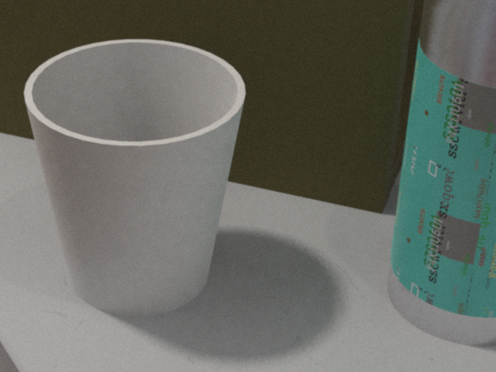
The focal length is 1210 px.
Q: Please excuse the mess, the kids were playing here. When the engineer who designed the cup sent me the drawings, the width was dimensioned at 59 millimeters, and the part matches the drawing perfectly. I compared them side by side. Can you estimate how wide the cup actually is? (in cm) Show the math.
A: Physical span ≈ 5.9 cm, as given
No estimate is needed, so the answer is 5.9 cm.
